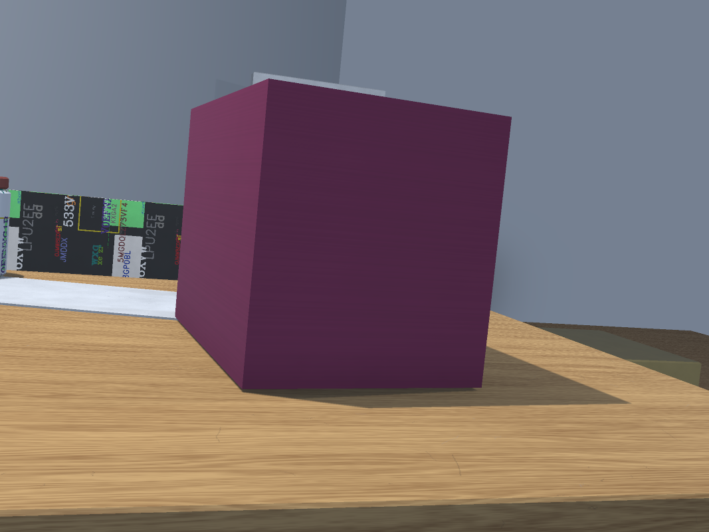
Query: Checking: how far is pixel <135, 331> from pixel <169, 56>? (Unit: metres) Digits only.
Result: 3.755
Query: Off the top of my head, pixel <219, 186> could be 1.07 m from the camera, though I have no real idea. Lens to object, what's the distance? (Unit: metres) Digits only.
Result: 0.666
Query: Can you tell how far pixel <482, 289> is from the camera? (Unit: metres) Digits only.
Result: 0.624
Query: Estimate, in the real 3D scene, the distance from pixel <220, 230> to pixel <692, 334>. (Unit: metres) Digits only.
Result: 6.337
